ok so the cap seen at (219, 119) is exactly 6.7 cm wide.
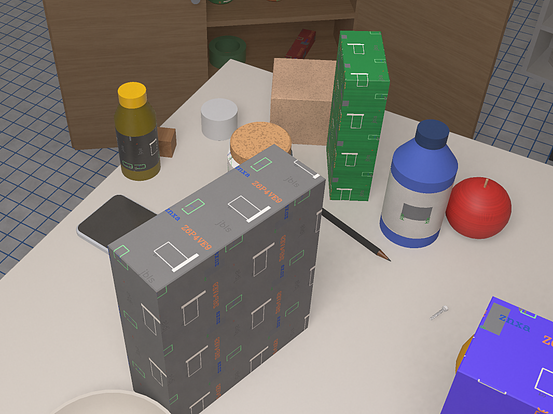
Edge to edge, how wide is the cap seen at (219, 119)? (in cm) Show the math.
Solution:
Physical span ≈ 6.7 cm (given)
Answer: 6.7 cm
